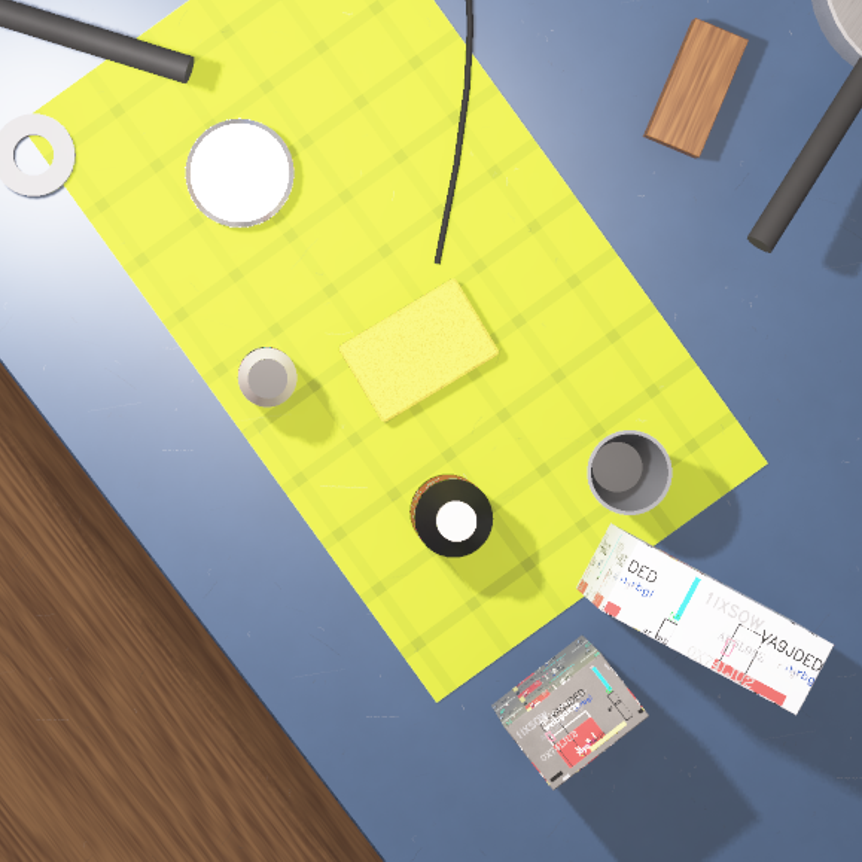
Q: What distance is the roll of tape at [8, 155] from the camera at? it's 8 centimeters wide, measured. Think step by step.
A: Physical span ≈ 8.0 cm (from the question)
Endpoints: (4, 126), (62, 184)
Apparent span = √((62 - 4)² + (184 - 126)²) = 82 px
Focal length ≈ 4080 px
Distance = focal length · physical span / apparent span = 4080 · 8.0 / 82 = 398.0 cm
